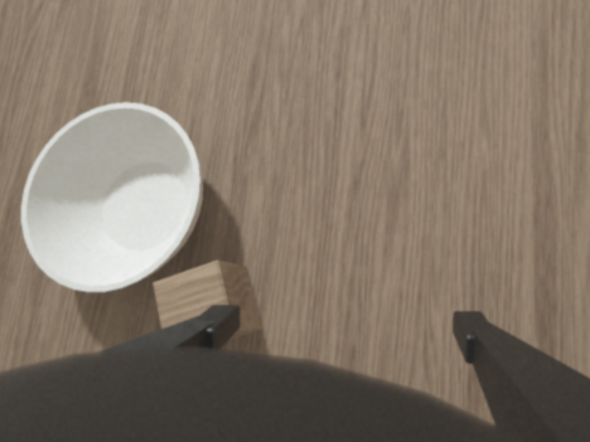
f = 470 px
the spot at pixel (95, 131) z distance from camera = 28.1 centimetres
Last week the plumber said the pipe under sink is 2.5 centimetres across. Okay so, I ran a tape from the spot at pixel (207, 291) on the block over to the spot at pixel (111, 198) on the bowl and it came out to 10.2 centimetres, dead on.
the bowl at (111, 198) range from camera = 29.3 centimetres
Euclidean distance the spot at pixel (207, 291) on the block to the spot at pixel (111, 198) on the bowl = 10.2 centimetres
